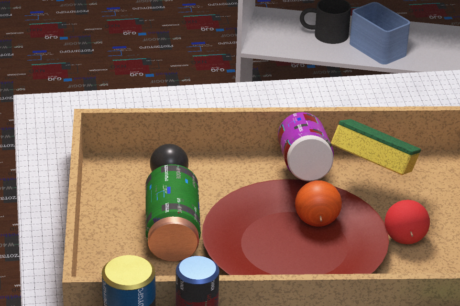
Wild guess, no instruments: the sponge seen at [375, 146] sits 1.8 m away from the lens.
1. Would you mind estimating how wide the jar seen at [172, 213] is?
0.07 m
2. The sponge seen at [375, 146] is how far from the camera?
2.01 m
